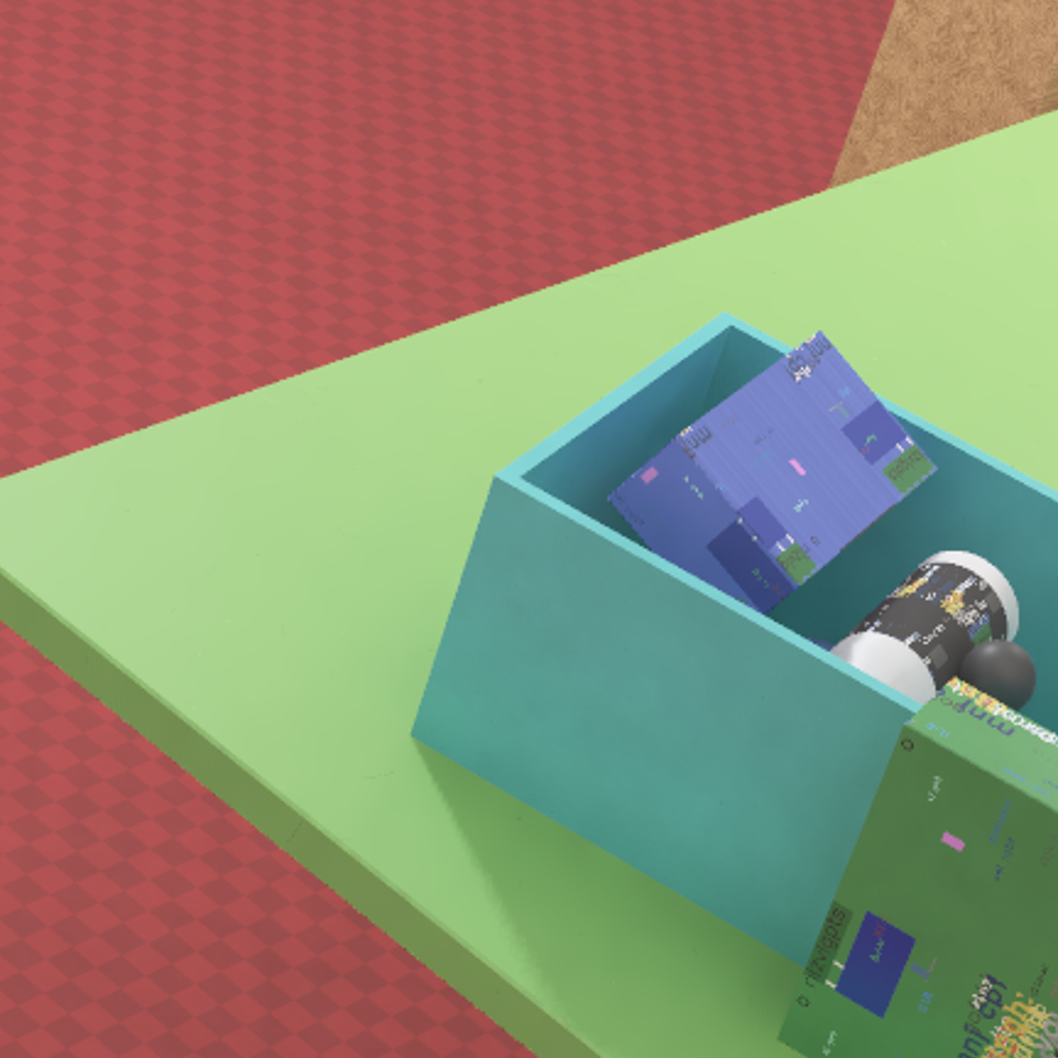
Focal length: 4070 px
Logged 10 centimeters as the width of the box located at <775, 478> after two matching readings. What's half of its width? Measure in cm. 5 cm
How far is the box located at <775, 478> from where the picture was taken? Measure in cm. 213 cm
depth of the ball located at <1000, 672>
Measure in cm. 212 cm
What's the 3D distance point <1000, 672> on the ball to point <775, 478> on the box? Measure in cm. 16 cm
